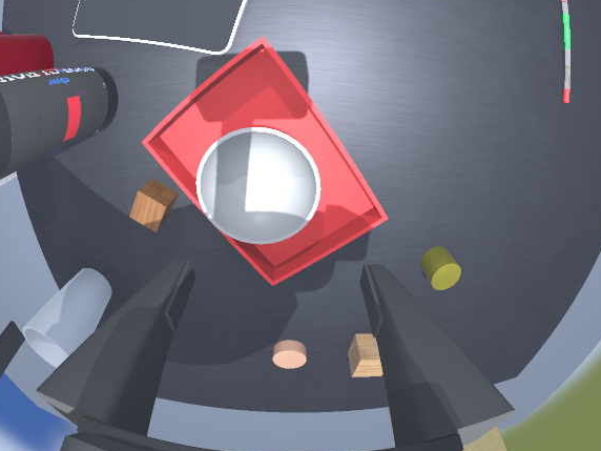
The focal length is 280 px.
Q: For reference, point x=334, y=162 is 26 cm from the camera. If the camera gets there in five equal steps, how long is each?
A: It works out to 5.2 cm.
